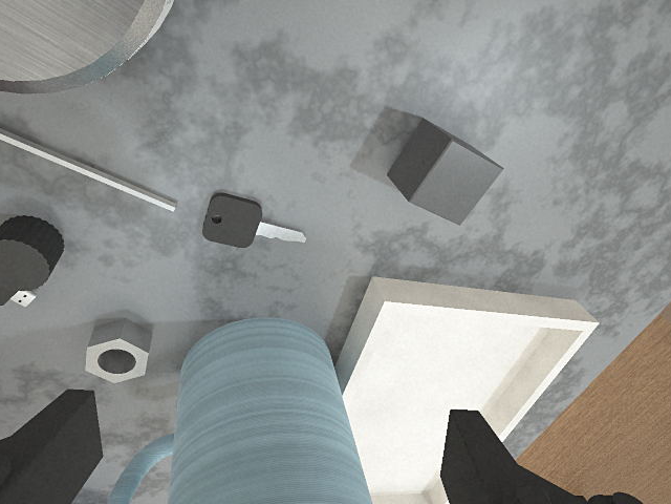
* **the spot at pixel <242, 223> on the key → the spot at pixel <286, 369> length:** 6.7 cm
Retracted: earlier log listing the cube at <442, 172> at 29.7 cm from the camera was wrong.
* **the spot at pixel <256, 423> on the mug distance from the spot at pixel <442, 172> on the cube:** 11.7 cm
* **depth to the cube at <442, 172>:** 15.3 cm
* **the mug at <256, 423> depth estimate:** 15.7 cm
